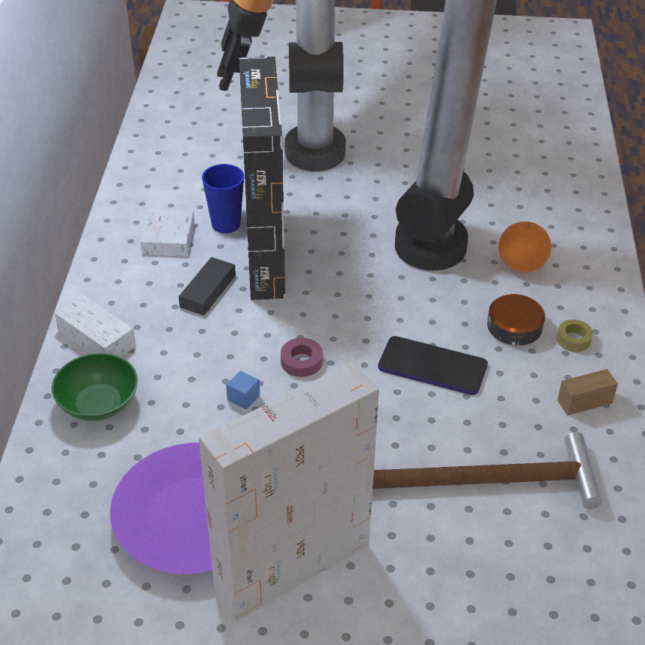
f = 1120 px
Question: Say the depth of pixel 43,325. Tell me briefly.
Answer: Its depth is about 2.01 metres.

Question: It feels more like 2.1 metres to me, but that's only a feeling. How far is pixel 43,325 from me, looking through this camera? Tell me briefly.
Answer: 2.01 metres or so.

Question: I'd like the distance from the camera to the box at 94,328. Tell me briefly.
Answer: The camera is 1.66 metres from the box at 94,328.

